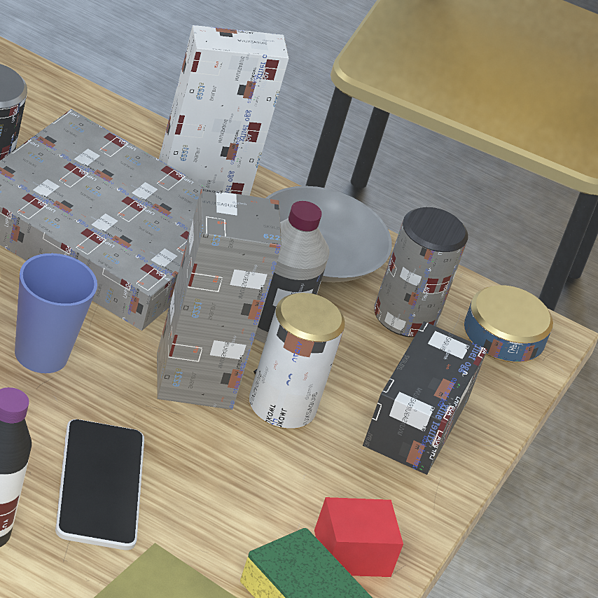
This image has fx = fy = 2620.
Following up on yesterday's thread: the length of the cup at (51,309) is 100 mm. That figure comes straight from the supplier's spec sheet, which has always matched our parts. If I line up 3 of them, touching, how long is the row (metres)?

0.3 m

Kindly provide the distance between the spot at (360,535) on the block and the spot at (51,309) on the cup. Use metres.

about 0.31 m

